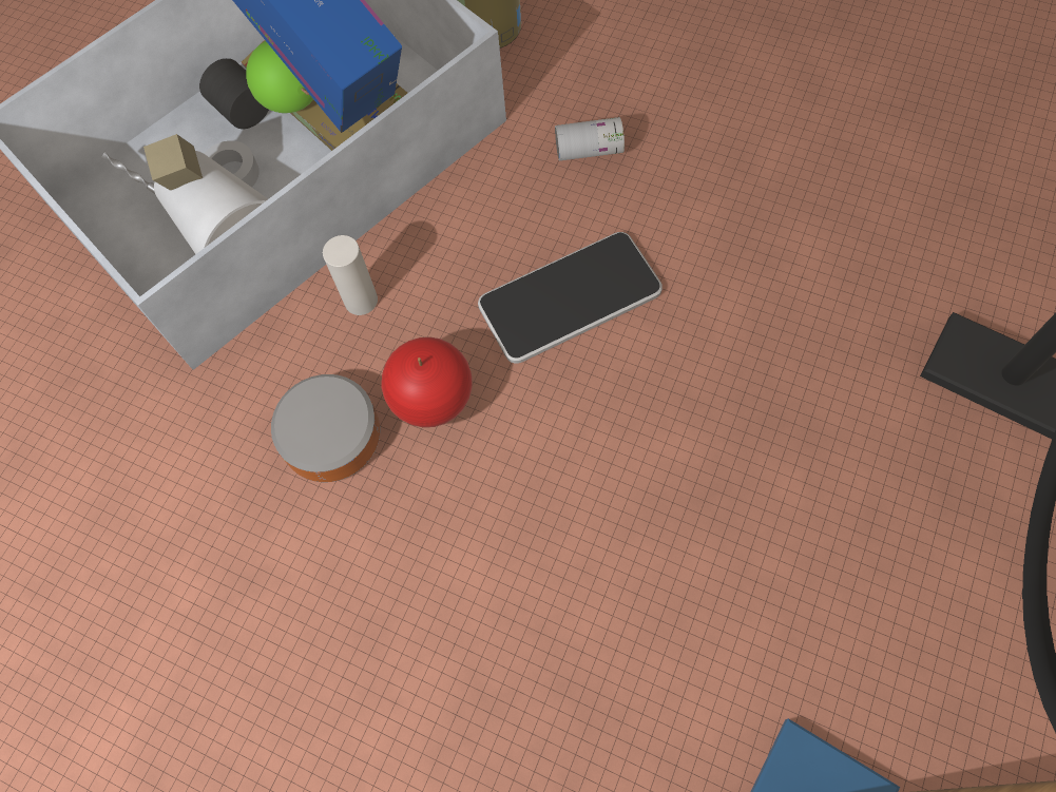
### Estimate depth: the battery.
about 34.9 in

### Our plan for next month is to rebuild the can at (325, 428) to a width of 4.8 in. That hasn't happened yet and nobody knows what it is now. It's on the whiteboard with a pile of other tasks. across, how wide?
about 3.3 in

